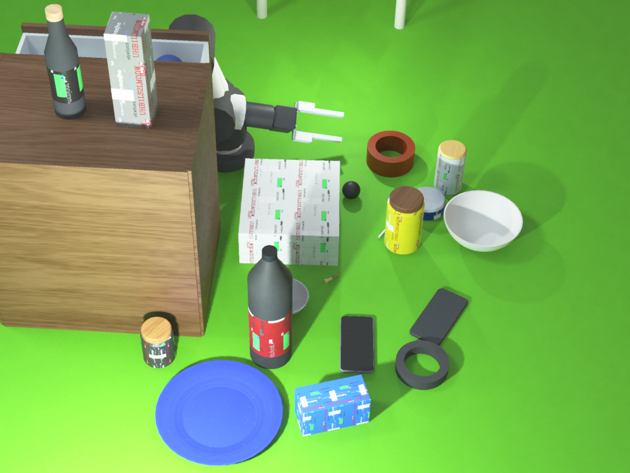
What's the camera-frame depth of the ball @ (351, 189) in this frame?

Looks like 2.75 m.

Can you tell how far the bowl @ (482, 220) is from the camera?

2.73 m or so.

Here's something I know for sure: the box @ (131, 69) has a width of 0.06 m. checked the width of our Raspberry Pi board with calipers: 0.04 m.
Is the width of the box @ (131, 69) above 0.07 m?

no

